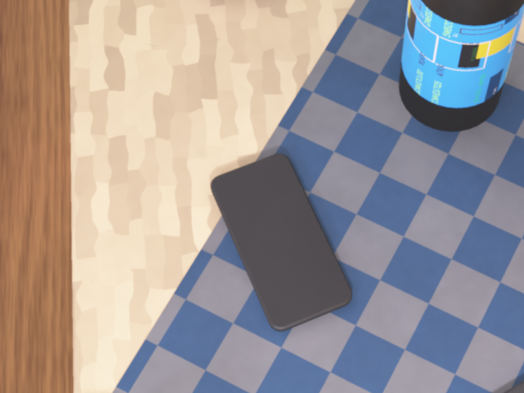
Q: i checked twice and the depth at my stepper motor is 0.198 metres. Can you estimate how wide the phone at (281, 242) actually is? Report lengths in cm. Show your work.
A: Distance ≈ 88.4 cm
Edge pixels: (241, 258), (319, 224)
Size in the image = √((319 - 241)² + (258 - 224)²) = 85 px
Focal length ≈ 1110 px
Actual size = distance × size in the image / focal length = 88.4 × 85 / 1110 = 6.8 cm
